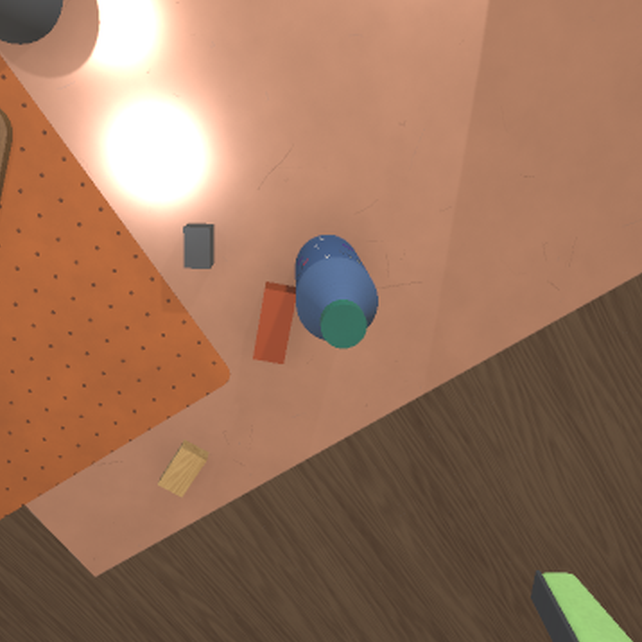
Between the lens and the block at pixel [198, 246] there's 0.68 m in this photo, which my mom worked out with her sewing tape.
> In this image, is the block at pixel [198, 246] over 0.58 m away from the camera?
yes
